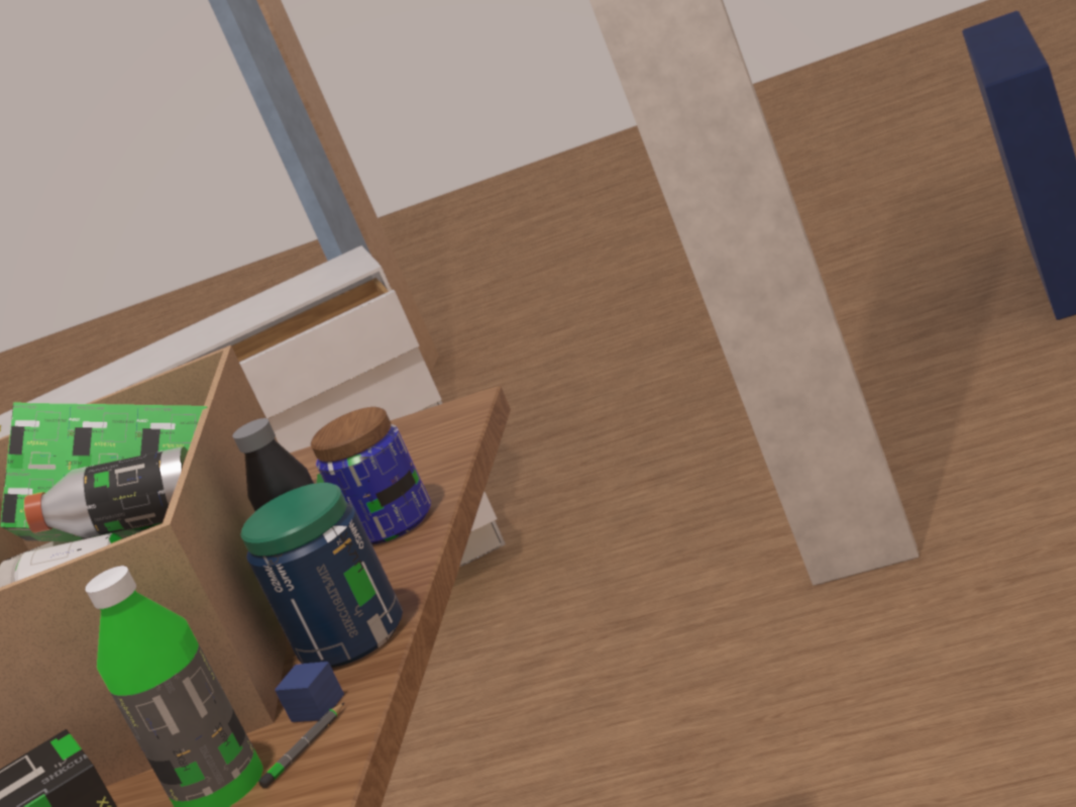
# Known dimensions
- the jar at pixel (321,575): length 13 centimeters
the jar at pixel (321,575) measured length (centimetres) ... 13
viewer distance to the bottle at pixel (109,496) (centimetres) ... 131
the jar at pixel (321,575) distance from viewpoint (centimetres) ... 124
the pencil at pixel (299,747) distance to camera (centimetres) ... 117
